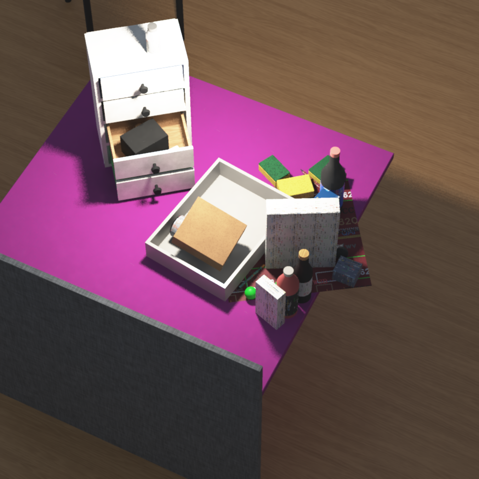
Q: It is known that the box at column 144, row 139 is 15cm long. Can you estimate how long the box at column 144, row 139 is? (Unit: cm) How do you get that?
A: Physical span ≈ 15.0 cm, as given
So the length is 15.0 cm.
